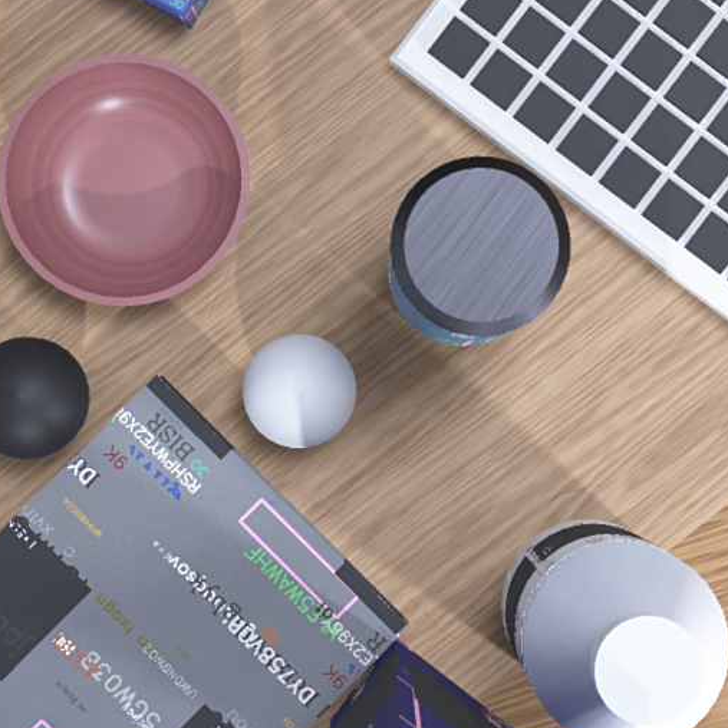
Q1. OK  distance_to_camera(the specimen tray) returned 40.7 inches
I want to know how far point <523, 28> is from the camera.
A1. Approximately 26.6 inches.

